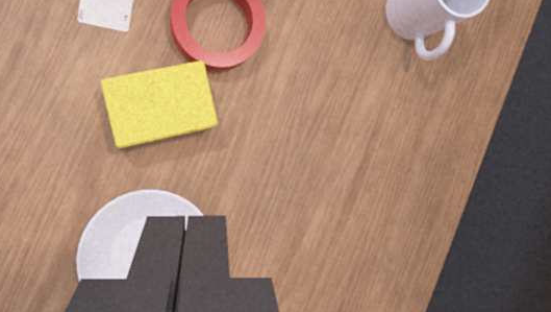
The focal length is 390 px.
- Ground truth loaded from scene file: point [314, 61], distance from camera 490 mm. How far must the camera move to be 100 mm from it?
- 390 mm.
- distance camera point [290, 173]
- 478 mm.
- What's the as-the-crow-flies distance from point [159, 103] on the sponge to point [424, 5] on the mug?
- 313 mm.
